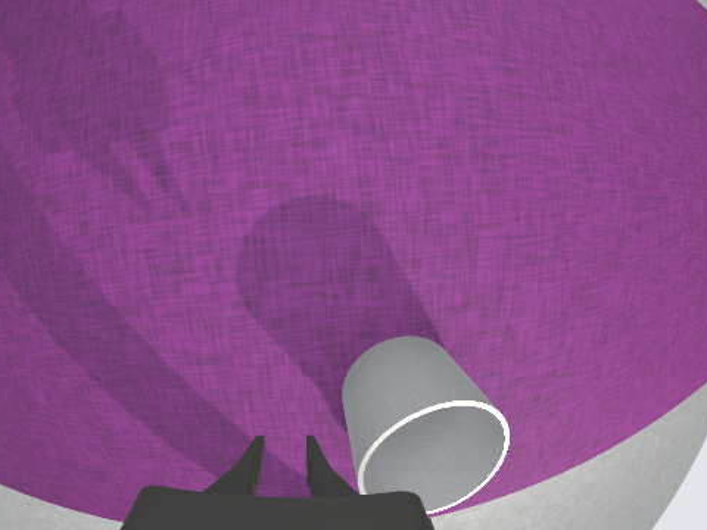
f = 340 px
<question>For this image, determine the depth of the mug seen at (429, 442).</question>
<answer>237 mm</answer>
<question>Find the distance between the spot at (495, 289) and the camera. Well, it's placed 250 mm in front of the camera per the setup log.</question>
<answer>250 mm</answer>
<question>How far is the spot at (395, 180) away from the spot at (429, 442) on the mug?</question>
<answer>199 mm</answer>
